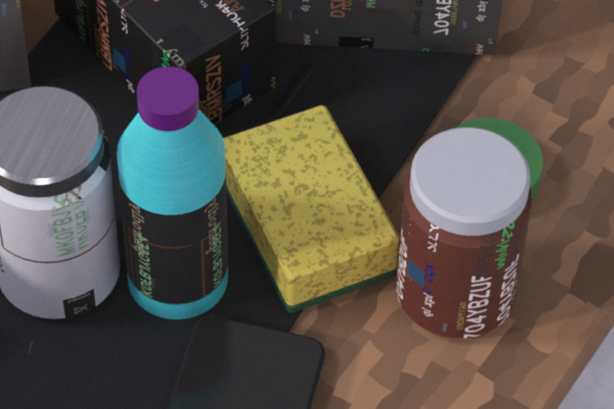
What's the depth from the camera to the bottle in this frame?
Roughly 42.7 in from the viewpoint.
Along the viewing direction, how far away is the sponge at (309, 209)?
About 46.1 in.
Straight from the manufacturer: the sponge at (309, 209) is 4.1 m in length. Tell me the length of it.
Roughly 4.1 in. The 4.1 m figure must have the wrong number or unit.
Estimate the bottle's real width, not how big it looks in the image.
Just about 2.1 in.
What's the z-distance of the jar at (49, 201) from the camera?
Close to 42.8 in.
